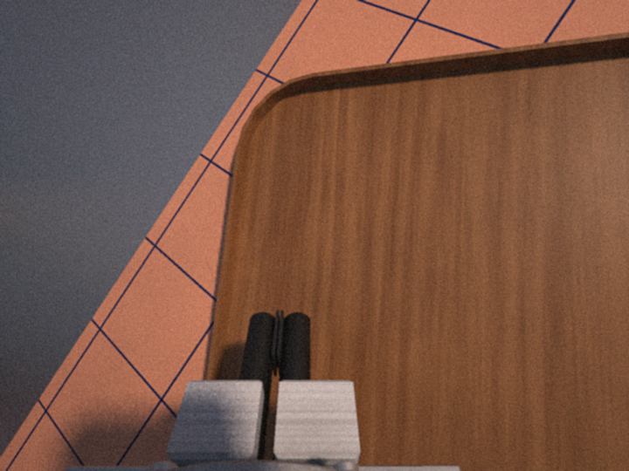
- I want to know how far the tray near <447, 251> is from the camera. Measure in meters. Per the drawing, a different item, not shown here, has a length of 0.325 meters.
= 0.131
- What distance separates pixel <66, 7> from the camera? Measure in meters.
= 1.281
